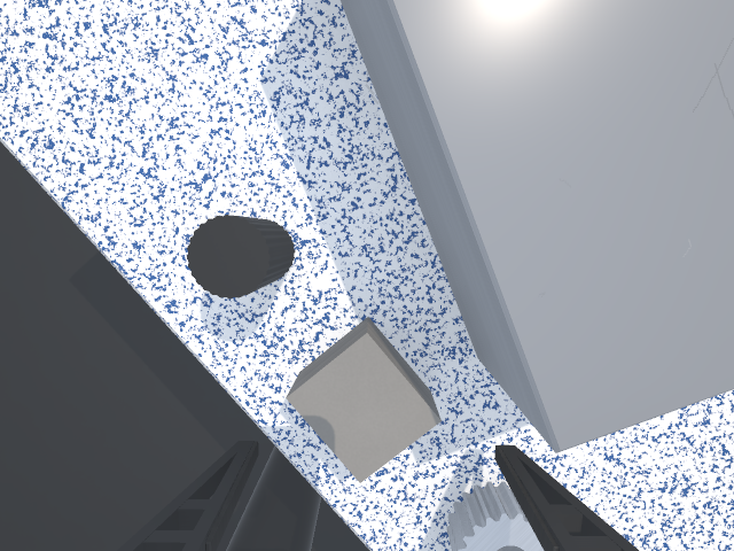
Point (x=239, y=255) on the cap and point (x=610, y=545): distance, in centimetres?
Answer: Roughly 10.4 cm in a straight line.
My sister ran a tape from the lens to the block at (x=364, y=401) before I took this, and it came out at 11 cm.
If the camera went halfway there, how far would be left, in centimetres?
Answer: It works out to 5.5 cm.
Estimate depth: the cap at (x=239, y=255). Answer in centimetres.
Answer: The camera is 9.7 cm from the cap at (x=239, y=255).
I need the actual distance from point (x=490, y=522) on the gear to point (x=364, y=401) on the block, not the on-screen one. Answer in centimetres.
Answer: Straight line: 5.6 cm.
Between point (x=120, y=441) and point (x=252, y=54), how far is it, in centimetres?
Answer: I get 109.4 cm.
